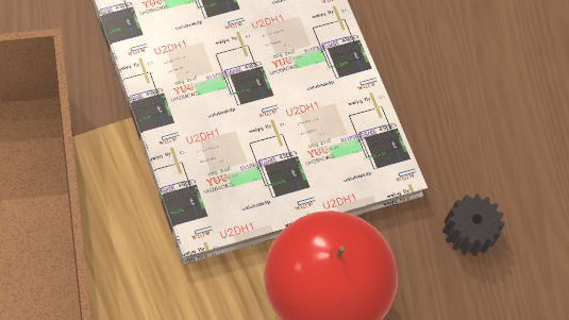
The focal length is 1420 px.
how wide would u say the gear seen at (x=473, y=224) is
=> 29mm
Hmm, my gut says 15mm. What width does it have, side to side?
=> 29mm
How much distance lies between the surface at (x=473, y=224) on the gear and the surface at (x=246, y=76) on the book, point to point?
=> 150mm
